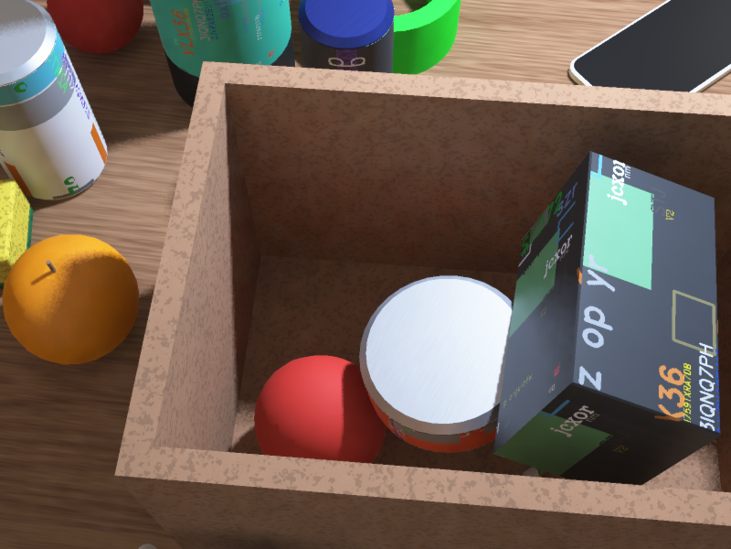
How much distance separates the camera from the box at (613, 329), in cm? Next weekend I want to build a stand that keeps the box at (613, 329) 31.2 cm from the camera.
35.6 cm
